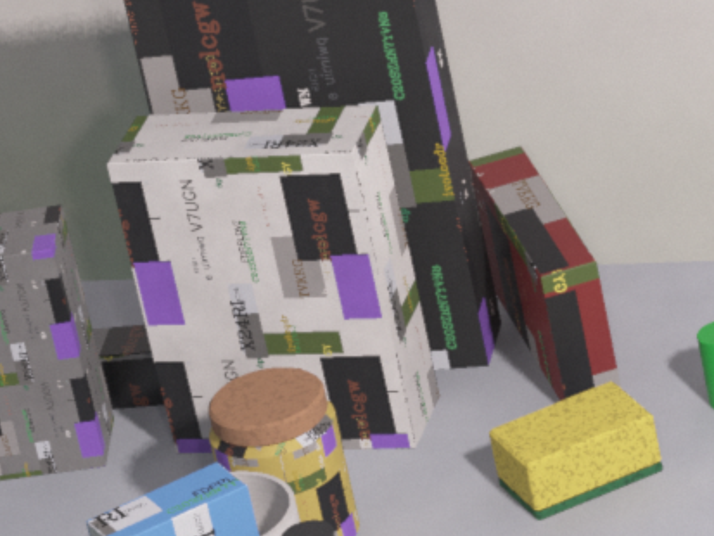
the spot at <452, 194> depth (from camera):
3.41m
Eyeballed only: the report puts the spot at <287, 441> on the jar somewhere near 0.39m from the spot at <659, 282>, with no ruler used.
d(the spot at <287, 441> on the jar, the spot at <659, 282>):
0.37m
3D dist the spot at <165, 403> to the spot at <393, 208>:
0.2m
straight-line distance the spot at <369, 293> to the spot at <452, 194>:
0.1m
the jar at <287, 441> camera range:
3.25m
